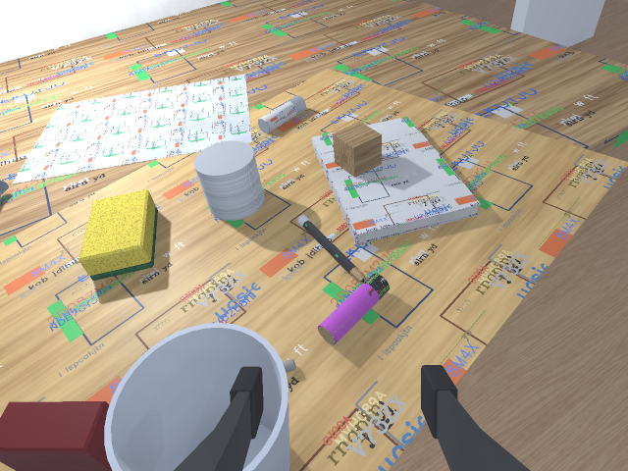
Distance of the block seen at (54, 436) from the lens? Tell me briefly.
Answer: 246 mm.
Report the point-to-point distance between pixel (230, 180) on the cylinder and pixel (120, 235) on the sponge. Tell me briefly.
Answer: It comes to 111 mm.
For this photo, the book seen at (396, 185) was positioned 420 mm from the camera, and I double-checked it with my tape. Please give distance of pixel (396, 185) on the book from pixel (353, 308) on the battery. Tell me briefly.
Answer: It comes to 154 mm.
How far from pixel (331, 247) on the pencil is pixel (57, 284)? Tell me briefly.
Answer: It comes to 251 mm.
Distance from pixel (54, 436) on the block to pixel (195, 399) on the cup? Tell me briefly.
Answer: I get 80 mm.
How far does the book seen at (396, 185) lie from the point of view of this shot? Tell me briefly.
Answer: Using the given value, 420 mm.
